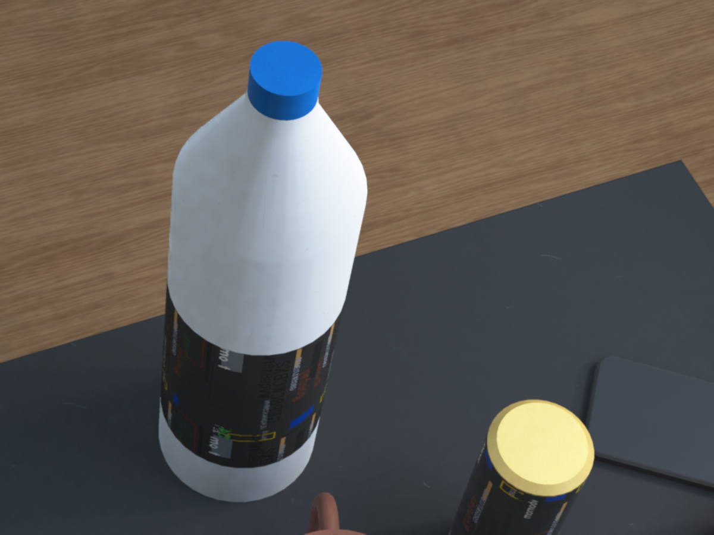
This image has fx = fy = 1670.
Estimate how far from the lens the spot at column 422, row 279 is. 1020 millimeters or so.
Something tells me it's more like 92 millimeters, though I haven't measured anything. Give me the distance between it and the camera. Close to 1020 millimeters.
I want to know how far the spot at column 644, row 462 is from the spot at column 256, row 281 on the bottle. Straight line: 318 millimeters.
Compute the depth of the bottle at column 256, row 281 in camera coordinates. Approximately 742 millimeters.
